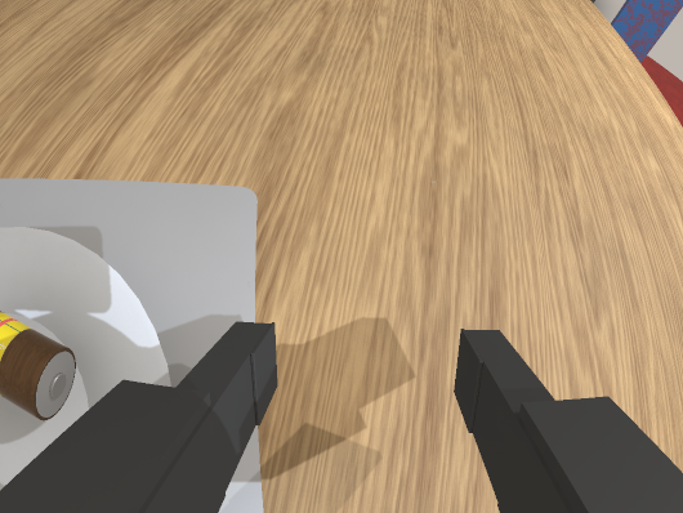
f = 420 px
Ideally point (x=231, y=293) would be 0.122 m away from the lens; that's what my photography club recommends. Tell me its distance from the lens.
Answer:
0.164 m
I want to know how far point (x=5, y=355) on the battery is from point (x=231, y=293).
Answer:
0.09 m
